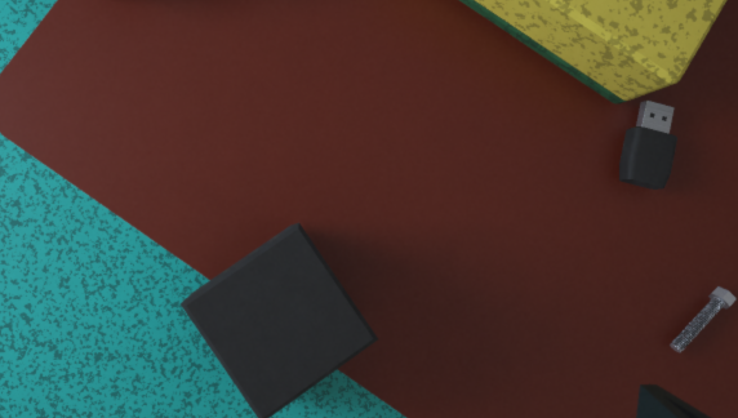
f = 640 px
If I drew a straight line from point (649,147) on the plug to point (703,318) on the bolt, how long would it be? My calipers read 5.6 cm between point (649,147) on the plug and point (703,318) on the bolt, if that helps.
5.6 cm.

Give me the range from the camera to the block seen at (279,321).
Approximately 15.6 cm.

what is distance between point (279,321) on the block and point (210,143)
Approximately 6.4 cm.

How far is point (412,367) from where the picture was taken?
Approximately 19.8 cm.

